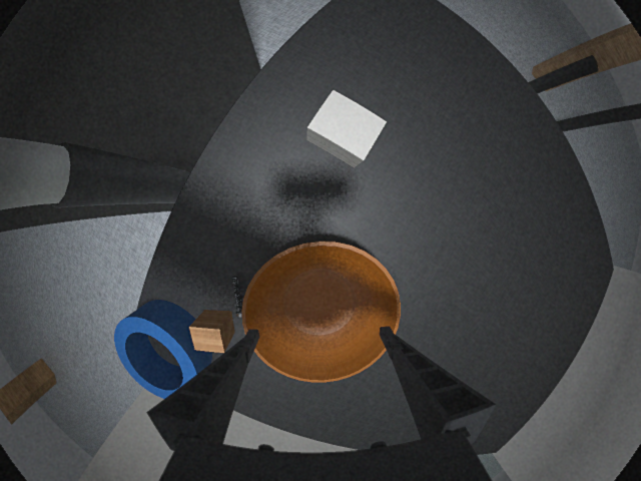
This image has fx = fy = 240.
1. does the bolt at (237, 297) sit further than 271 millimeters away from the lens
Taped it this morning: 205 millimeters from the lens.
no
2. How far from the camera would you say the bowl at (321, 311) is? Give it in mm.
215 millimeters.
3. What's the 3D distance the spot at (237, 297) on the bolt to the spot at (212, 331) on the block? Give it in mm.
Straight line: 41 millimeters.
